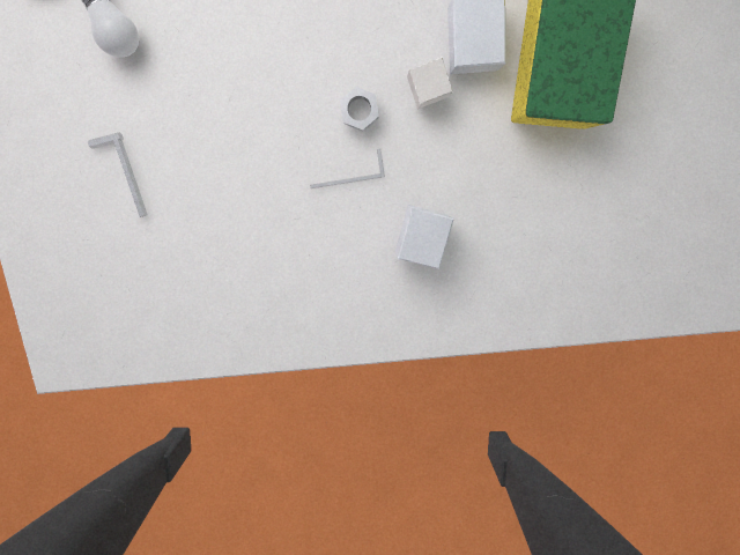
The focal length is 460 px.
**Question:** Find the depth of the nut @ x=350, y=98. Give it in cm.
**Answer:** 32.3

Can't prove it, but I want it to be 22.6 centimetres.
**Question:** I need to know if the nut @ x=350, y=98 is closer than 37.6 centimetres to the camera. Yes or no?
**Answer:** Yes

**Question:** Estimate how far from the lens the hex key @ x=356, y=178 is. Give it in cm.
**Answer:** 34.6

